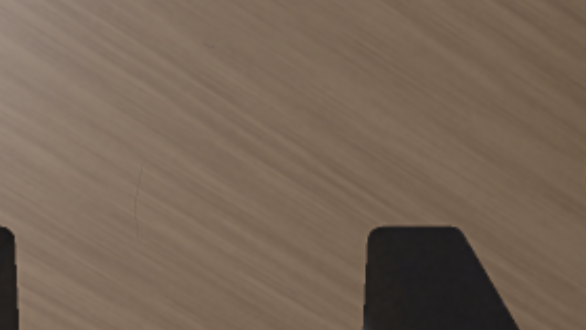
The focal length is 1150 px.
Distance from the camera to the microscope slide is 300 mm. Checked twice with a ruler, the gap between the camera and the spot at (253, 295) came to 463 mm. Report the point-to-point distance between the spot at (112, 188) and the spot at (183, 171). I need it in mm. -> 29 mm
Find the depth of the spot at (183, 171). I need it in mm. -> 444 mm
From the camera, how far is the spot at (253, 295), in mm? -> 463 mm
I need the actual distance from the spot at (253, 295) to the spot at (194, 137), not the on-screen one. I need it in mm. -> 70 mm
